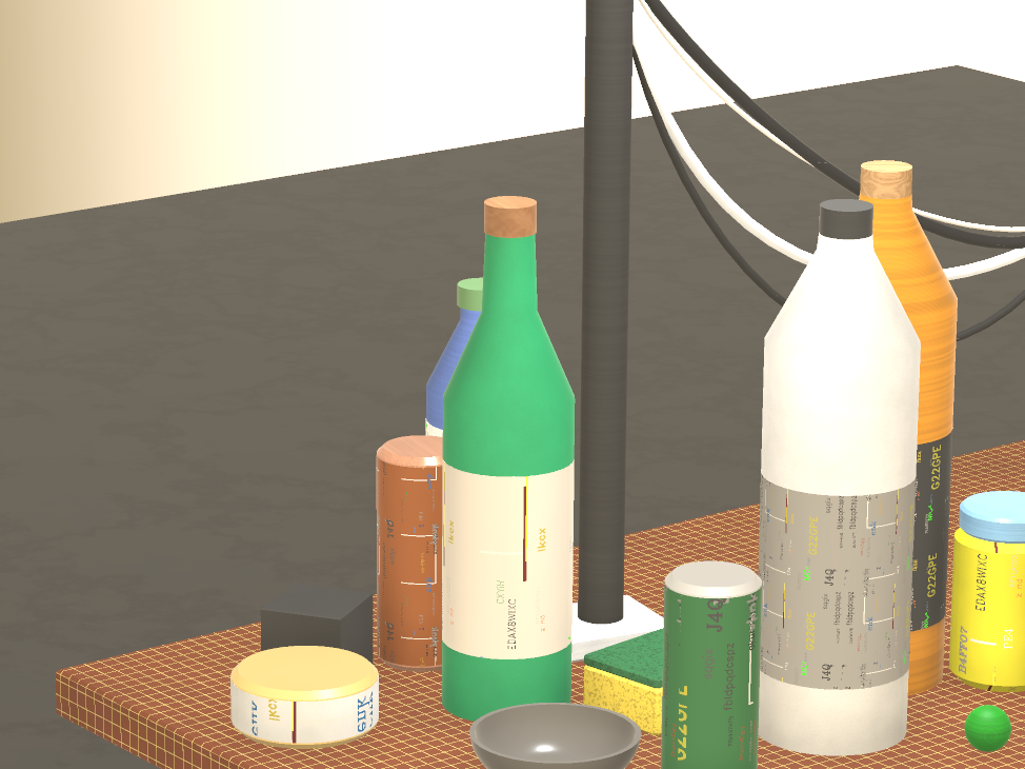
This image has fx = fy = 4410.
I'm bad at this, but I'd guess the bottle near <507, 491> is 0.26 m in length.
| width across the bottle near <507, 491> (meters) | 0.07 |
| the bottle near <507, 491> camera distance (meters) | 2.51 |
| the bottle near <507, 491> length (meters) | 0.3 |
